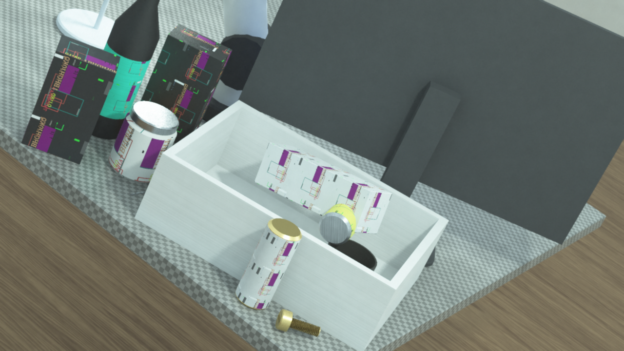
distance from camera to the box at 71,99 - 2.3 metres
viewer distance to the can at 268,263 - 2.2 metres
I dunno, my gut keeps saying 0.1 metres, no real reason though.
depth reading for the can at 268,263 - 2.2 metres
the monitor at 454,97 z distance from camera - 2.5 metres
